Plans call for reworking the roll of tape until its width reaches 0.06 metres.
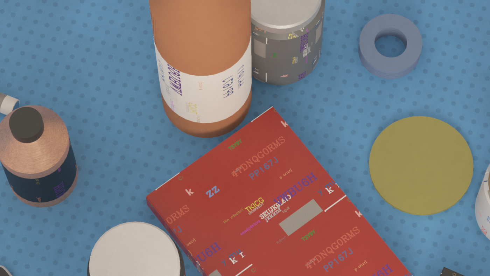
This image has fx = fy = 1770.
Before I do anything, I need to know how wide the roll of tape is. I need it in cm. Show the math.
Distance from the camera ≈ 172.8 cm
Edge pixels: (359, 40), (420, 52)
Size in the image = √((420 − 359)² + (52 − 40)²) = 62 px
Actual size = distance from the camera × size in the image ÷ focal length = 172.8 × 62 ÷ 1770 = 6.1 cm
